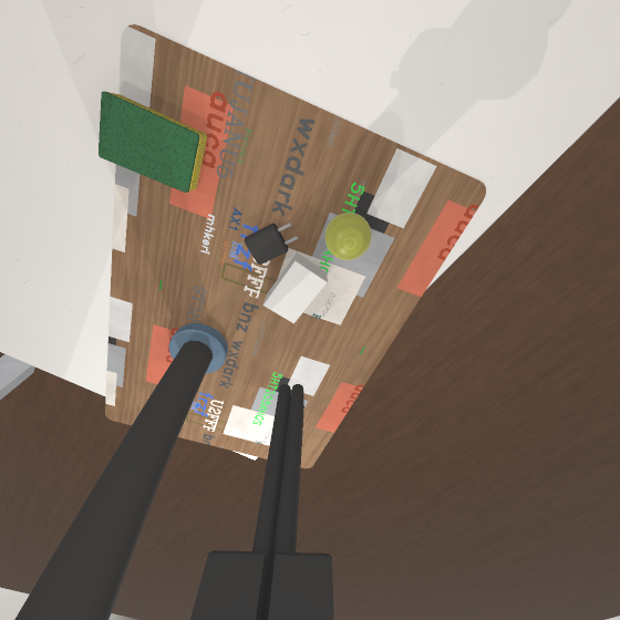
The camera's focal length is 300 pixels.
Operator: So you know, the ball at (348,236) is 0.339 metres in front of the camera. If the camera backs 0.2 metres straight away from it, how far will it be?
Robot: 0.539 metres
